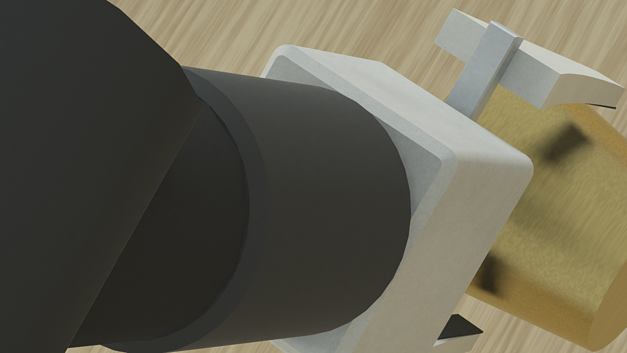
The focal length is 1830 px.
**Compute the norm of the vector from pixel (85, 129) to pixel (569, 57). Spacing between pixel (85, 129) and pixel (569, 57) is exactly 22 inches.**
22 inches

